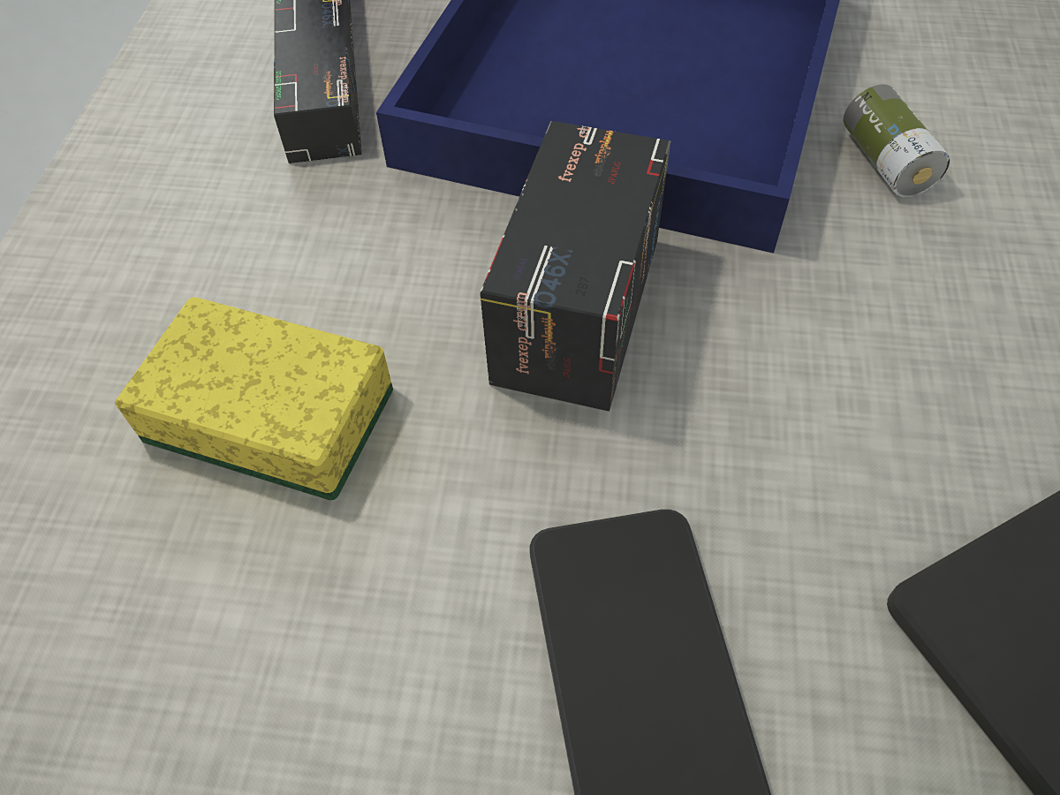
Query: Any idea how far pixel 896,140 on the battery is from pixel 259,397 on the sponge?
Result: 368 millimetres
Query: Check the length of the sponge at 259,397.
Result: 110 millimetres
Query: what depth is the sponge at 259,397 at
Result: 405 millimetres
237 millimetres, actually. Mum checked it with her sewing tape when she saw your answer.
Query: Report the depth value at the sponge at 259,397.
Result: 237 millimetres
